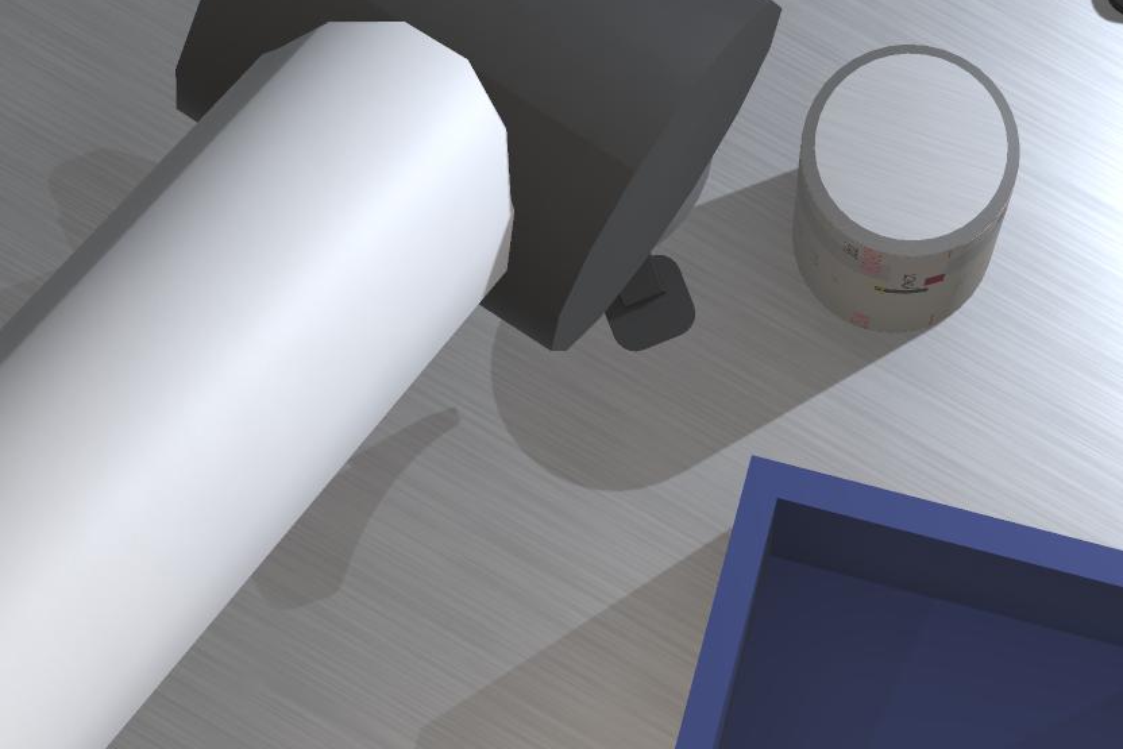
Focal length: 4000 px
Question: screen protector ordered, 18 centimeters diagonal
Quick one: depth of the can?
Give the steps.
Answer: Physical span ≈ 6.4 cm
Edge pixels: (799, 162), (1004, 214)
Apparent span = sqrt((1004 - 799)^2 + (214 - 162)^2) = 211 px
Depth = focal length * physical span / apparent span = 4000 * 6.4 / 211 = 121.3 cm
